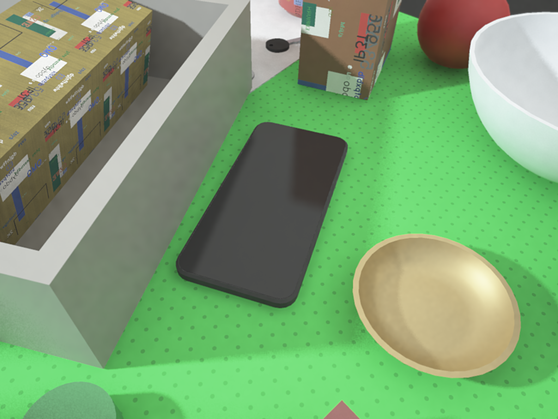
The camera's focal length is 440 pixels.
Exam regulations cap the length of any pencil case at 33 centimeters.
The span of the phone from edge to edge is 7.3 centimeters.
